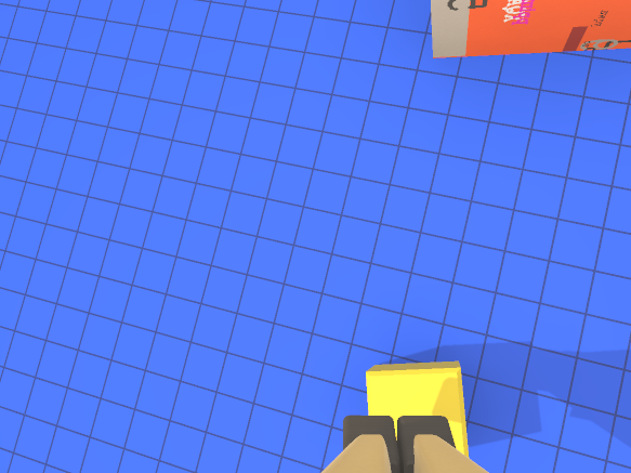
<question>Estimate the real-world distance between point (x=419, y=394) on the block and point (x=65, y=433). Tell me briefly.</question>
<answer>Going straight from point (x=419, y=394) on the block to point (x=65, y=433) covers 4.5 inches.</answer>
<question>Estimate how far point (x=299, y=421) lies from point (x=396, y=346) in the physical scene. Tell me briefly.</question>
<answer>The segment joining point (x=396, y=346) and point (x=299, y=421) has a length of 1.4 inches.</answer>
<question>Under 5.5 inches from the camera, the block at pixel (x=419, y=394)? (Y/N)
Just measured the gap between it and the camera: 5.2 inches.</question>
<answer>Y.</answer>
